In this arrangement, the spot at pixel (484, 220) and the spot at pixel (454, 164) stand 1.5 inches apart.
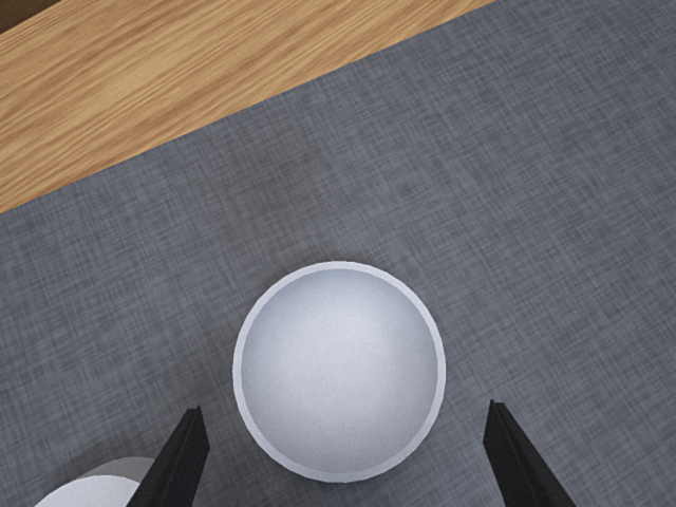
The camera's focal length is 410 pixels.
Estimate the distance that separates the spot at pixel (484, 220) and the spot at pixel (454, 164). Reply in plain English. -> 1.5 inches
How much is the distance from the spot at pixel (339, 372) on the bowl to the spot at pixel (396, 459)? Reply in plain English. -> 2 inches
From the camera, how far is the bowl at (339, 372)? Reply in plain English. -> That's 8.4 inches.
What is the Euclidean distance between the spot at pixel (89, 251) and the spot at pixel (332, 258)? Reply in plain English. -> It comes to 5.3 inches.
